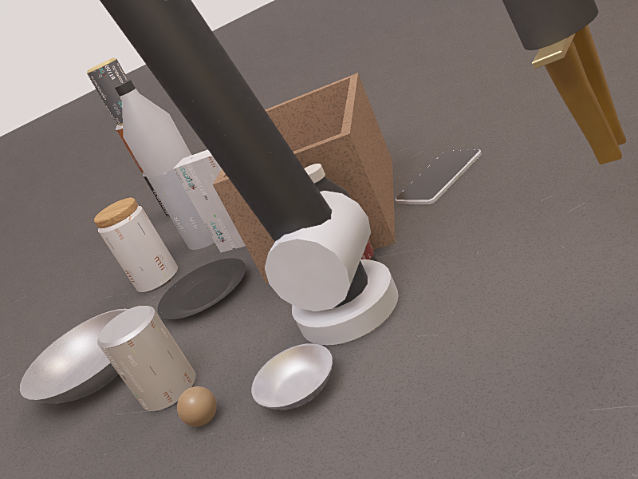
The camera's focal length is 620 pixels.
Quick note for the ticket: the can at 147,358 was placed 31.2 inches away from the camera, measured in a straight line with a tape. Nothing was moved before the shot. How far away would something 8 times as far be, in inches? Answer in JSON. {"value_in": 249.6}
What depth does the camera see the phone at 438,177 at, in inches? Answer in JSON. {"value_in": 42.3}
